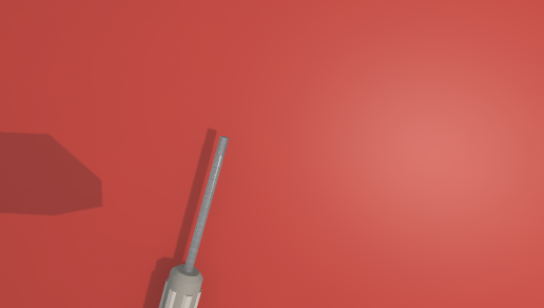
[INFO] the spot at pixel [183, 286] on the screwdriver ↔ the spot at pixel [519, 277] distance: 19.9 cm
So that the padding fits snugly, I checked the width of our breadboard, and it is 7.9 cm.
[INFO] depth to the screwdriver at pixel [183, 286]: 24.5 cm
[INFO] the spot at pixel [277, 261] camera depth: 26.9 cm
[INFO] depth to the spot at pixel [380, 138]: 26 cm
